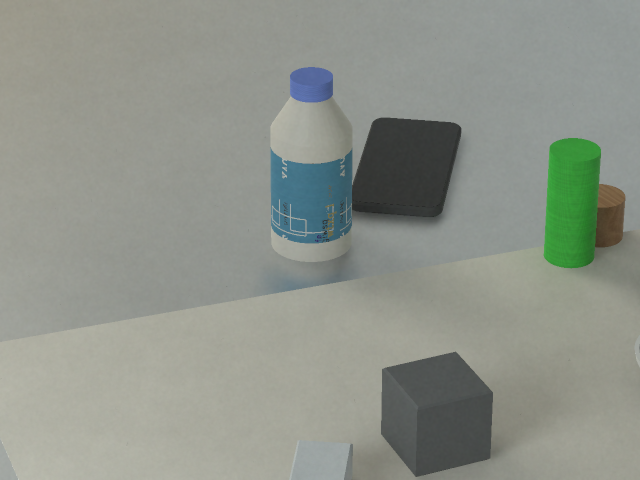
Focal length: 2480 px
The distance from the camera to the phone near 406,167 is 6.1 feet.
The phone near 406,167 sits 6.1 feet from the camera.
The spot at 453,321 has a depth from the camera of 5.5 feet.
